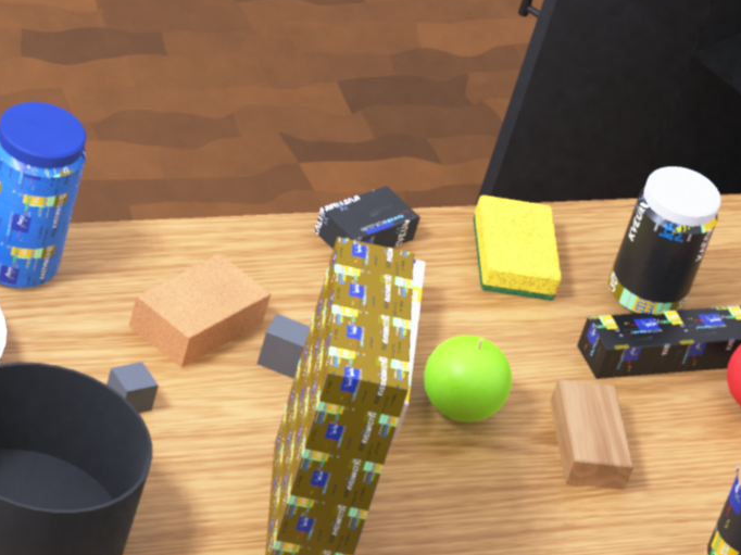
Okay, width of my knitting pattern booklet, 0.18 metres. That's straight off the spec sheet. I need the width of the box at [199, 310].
Approximately 0.07 metres.
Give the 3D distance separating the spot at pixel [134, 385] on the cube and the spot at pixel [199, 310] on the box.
Approximately 0.12 metres.
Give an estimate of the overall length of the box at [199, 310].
Approximately 0.11 metres.
